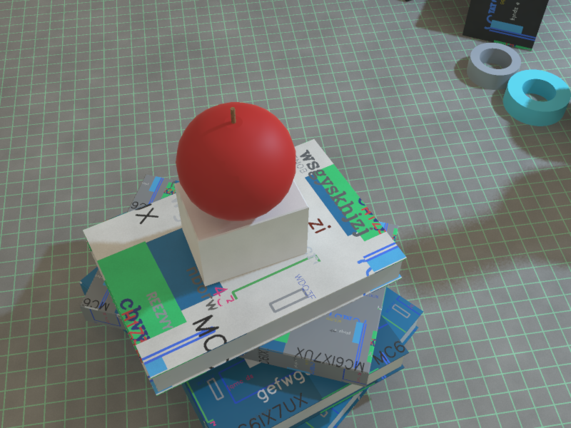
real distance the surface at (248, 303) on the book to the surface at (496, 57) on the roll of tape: 428 millimeters
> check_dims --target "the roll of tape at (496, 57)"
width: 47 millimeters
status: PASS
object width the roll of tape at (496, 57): 47 millimeters
